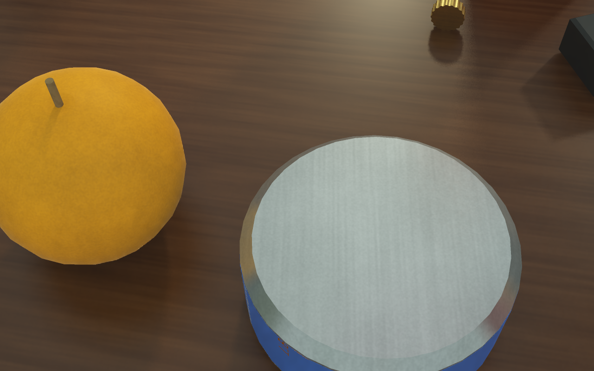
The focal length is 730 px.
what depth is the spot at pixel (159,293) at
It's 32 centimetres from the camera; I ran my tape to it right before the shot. 32 centimetres
